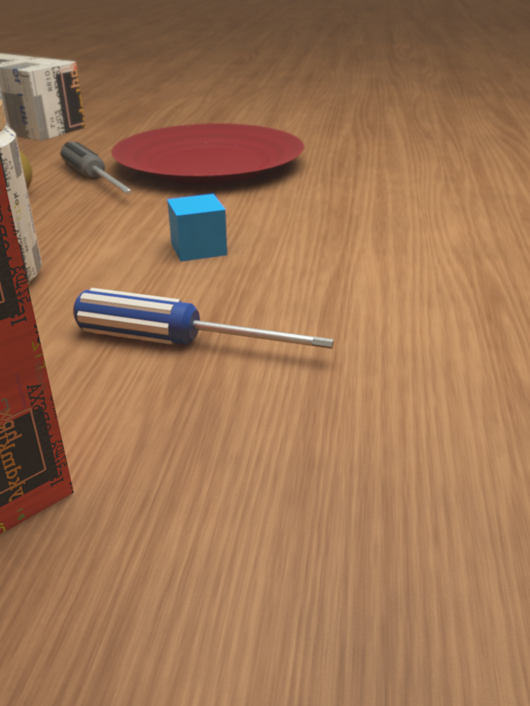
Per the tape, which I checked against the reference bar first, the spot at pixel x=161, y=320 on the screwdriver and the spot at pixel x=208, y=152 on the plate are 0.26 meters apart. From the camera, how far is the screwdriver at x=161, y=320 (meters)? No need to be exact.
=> 0.25 meters
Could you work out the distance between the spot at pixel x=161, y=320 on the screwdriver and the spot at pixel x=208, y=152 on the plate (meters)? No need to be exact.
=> 0.26 meters
